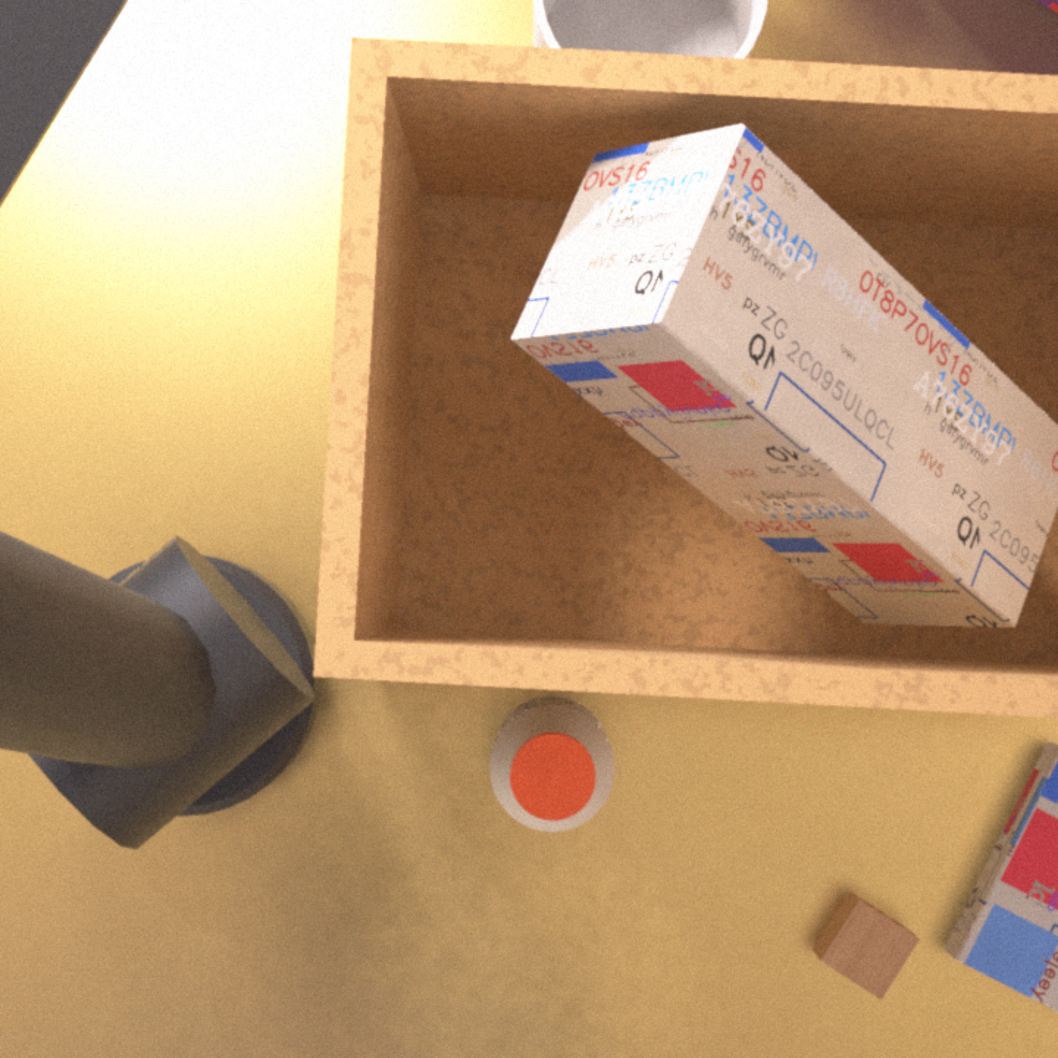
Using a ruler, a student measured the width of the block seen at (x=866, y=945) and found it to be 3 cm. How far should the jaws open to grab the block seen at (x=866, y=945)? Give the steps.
True span ≈ 3.0 cm (your figure)
No estimate is needed, so the answer is 3.0 cm.
